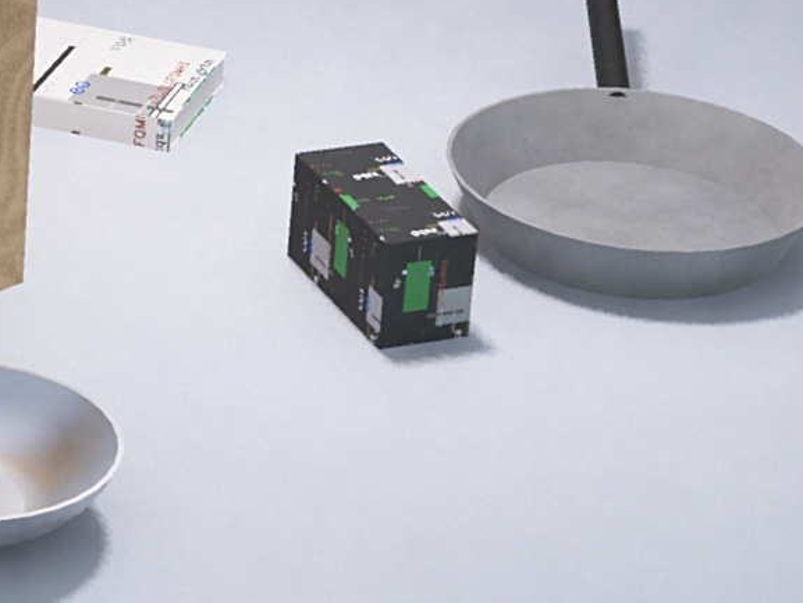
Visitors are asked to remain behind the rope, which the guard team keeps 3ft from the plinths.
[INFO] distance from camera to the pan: 9ft
